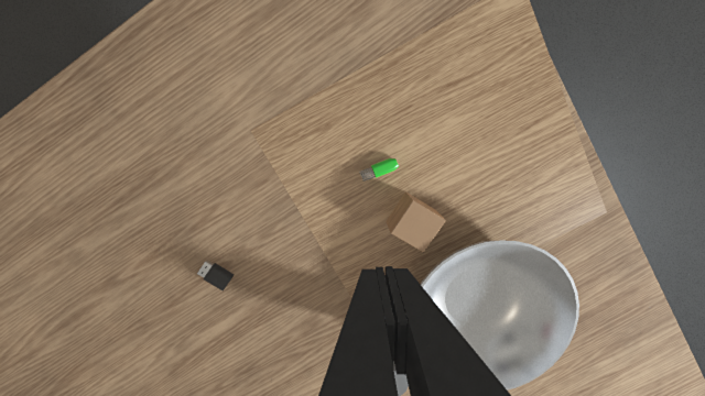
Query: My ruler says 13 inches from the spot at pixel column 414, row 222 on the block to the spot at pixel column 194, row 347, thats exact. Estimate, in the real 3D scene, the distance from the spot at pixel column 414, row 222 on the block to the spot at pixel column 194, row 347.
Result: 13 inches
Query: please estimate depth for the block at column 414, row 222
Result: 14.7 inches
